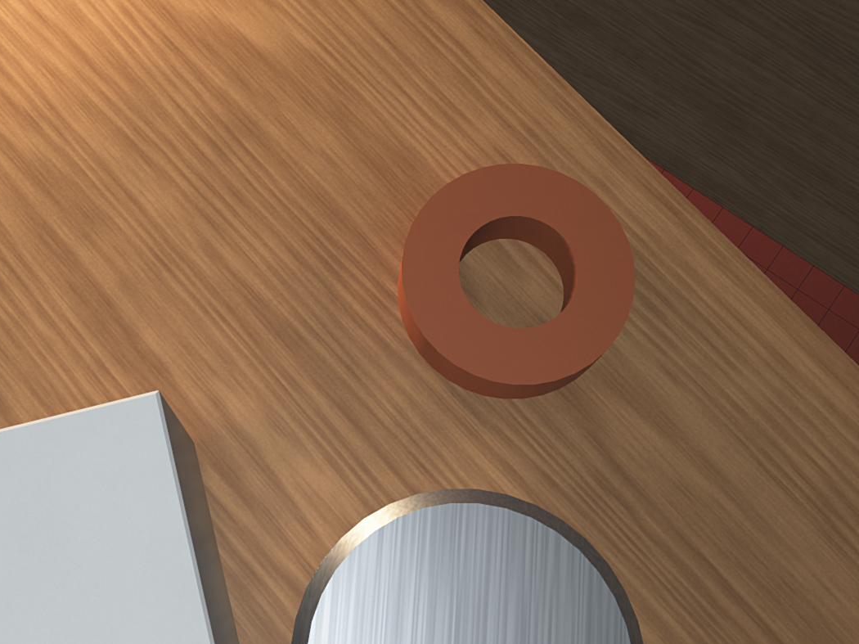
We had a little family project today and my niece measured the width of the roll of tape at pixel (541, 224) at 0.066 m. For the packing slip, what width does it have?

0.066 m

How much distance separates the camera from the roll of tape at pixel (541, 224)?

0.324 m

